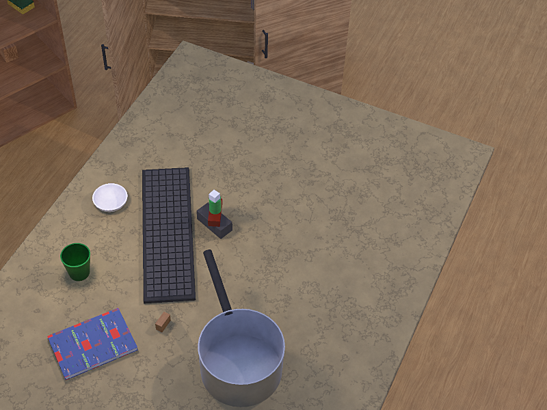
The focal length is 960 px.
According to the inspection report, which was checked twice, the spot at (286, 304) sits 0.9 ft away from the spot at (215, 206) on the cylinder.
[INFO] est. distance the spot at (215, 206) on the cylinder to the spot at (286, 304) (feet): 0.9
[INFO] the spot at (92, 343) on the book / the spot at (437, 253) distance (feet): 2.6
